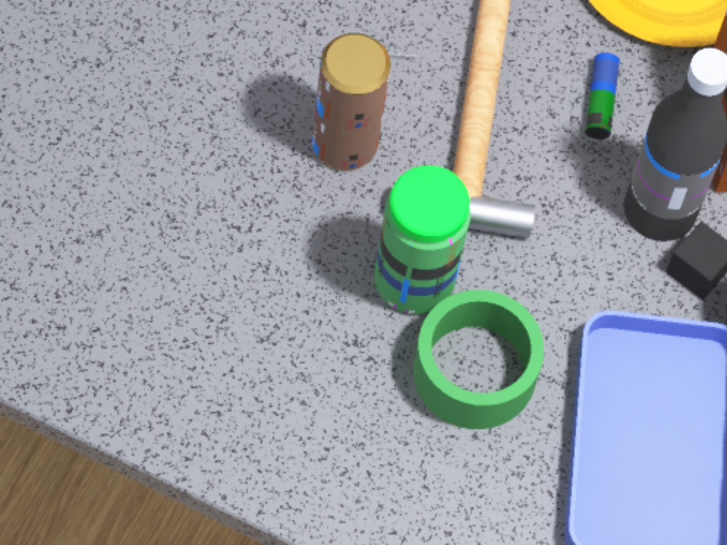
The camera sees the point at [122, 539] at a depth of 2.99 m.
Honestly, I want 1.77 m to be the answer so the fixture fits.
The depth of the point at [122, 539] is 2.99 m.
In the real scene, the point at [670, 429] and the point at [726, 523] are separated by 0.09 m, point to point.
